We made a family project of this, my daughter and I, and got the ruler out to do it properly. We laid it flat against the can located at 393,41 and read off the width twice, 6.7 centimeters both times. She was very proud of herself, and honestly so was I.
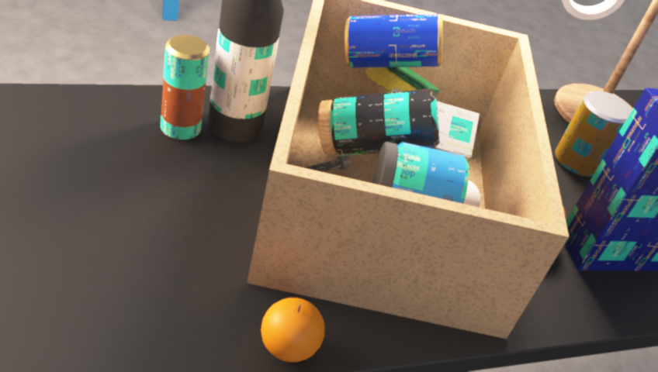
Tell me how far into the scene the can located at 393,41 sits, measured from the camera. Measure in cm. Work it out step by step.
Real size = 6.7 cm (your figure)
Edges: (392, 16), (394, 67)
Size in the image = √((394 − 392)² + (67 − 16)²) = 51 px
Focal length ≈ 730 px
Depth = focal length × real size / size in the image = 730 × 6.7 / 51 = 95.9 cm
